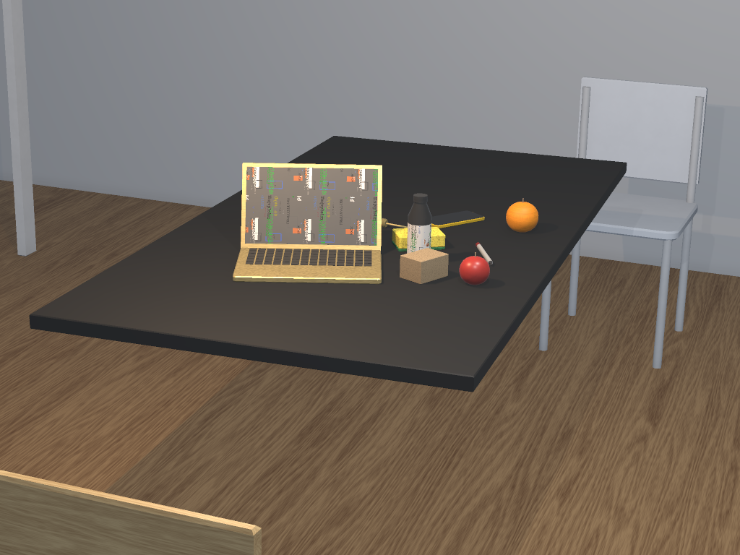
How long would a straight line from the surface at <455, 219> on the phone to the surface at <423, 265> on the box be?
About 0.47 m, straight-line.
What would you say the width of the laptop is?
0.3 m, roughly.
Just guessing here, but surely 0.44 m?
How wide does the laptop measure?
It's about 0.3 m across.
